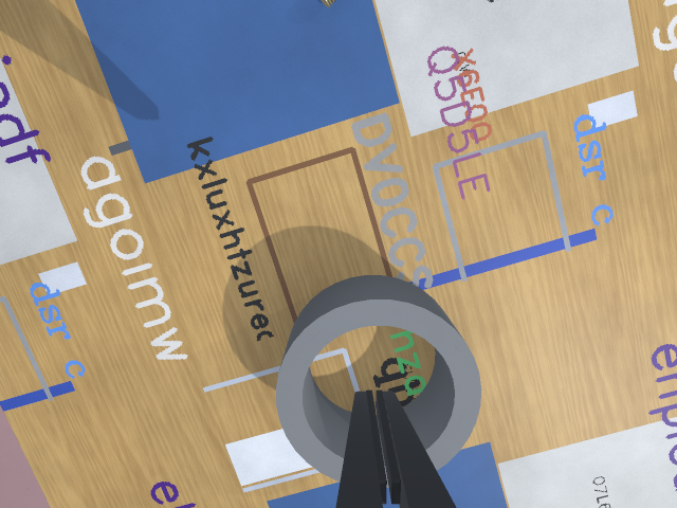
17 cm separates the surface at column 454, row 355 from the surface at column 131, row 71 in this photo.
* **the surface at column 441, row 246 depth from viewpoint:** 19.8 cm
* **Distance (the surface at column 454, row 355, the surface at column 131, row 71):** 17 cm
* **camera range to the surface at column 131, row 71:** 18.4 cm
